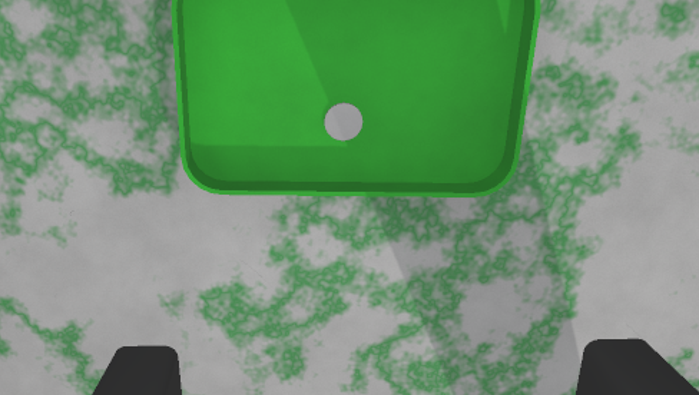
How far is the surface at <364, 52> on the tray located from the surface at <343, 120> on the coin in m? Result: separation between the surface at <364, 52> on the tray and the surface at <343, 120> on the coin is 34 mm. 0.034 metres
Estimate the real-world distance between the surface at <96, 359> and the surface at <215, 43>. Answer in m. Around 0.199 metres
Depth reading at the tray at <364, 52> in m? Around 0.295 metres
